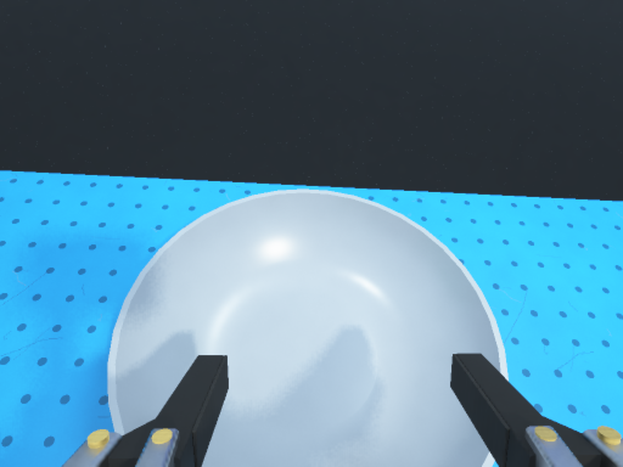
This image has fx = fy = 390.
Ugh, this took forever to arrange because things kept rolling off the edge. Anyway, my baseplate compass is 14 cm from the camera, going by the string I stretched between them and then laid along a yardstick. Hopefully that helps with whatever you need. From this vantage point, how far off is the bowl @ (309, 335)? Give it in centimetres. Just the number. 21.1
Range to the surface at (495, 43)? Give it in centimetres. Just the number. 243.3
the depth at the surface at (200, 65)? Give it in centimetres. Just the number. 202.1
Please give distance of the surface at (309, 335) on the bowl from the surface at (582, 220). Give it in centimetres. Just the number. 22.3
